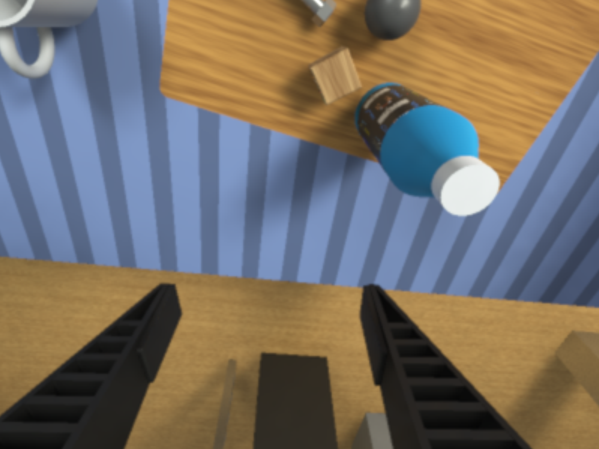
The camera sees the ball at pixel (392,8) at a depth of 23 cm.
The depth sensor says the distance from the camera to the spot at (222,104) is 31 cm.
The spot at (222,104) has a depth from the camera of 31 cm.
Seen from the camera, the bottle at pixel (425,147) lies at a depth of 19 cm.
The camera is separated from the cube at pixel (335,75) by 27 cm.
